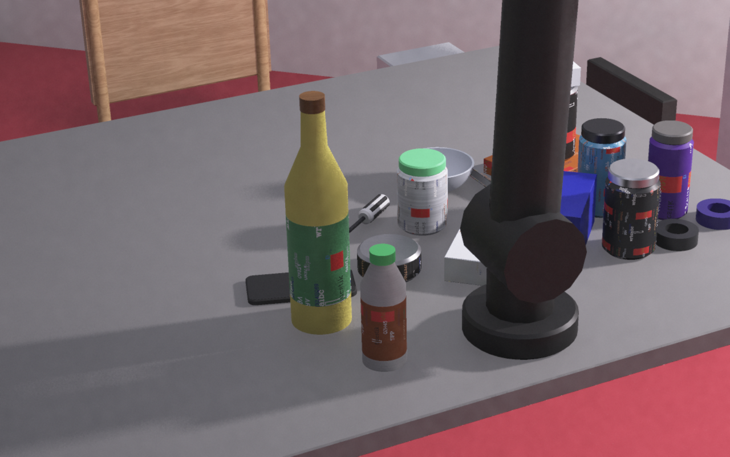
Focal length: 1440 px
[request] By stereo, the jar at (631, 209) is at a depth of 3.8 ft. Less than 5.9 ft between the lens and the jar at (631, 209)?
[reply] yes
